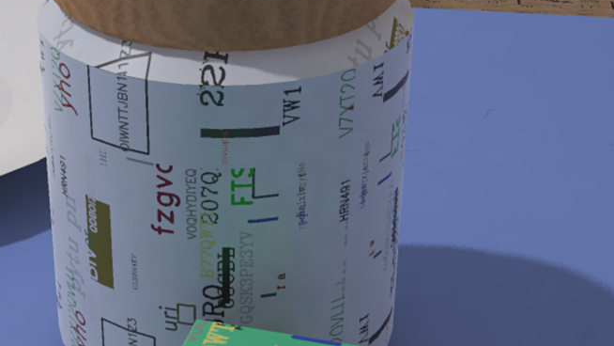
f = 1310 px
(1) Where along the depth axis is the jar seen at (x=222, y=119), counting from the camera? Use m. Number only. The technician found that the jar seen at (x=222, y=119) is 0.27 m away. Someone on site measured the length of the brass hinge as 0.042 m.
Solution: 0.27
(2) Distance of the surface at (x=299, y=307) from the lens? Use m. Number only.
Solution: 0.297
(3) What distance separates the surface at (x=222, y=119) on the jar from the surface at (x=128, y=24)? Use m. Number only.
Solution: 0.028
